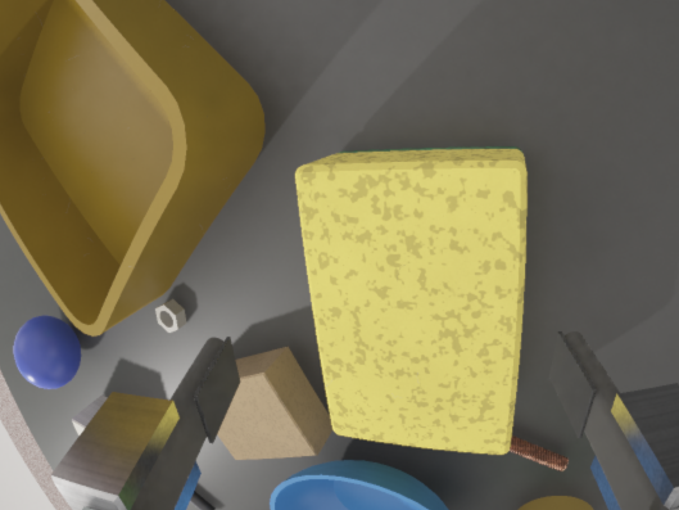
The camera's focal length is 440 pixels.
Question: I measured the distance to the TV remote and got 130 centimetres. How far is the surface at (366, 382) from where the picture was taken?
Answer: 16.3 centimetres

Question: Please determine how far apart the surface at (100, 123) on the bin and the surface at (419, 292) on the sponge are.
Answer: 20 centimetres

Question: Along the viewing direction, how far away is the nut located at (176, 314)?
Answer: 23.7 centimetres

